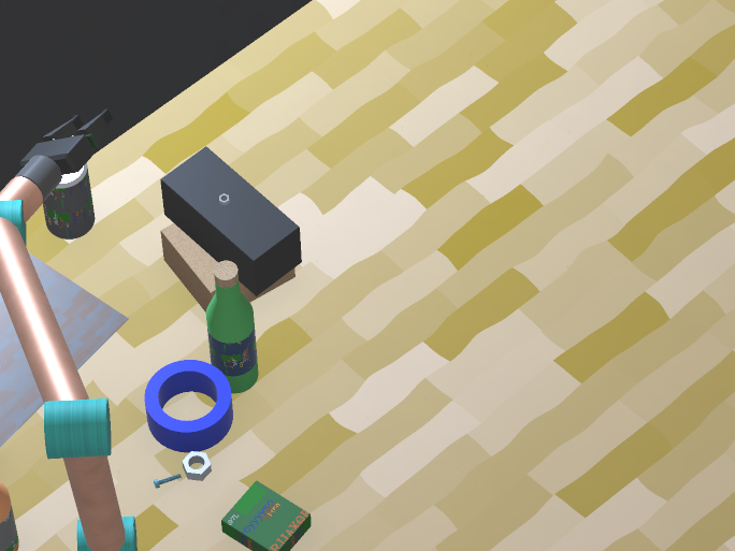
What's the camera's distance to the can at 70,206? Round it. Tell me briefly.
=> Somewhere near 4.2 metres.
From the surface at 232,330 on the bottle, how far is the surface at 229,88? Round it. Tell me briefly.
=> approx 0.5 metres
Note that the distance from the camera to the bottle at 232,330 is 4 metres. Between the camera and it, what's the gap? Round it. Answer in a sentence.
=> The stated value is 4 metres.
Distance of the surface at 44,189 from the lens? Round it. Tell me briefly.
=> 3.9 metres.
